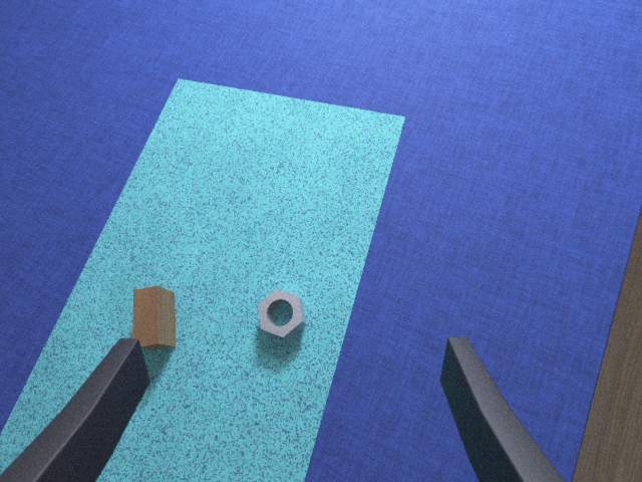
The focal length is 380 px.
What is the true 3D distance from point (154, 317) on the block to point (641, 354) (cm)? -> 132.4 cm.
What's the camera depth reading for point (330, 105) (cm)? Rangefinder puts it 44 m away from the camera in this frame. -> Roughly 43.6 cm. The 44 m figure must have the wrong number or unit.
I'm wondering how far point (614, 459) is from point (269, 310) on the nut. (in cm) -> 118 cm.
